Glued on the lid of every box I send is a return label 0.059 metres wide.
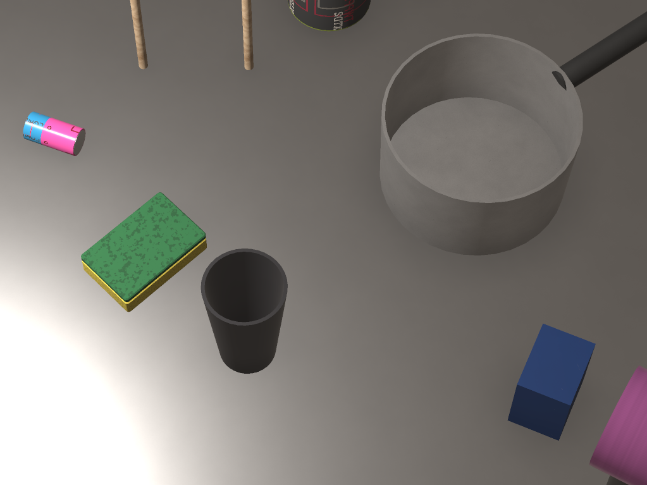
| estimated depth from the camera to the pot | 1.6 metres |
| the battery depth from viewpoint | 1.6 metres |
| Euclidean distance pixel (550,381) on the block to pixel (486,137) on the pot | 0.3 metres |
